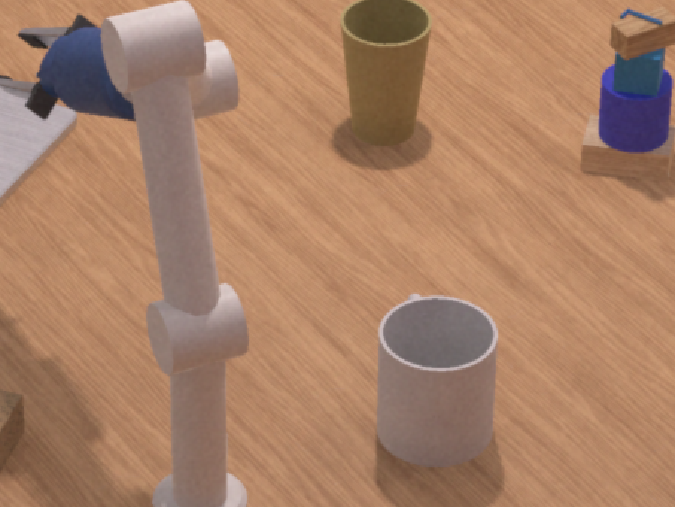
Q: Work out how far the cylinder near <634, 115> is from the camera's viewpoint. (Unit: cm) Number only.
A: 286
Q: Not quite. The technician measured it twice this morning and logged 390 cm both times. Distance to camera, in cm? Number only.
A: 390
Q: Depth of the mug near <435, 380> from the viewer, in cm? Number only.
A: 348
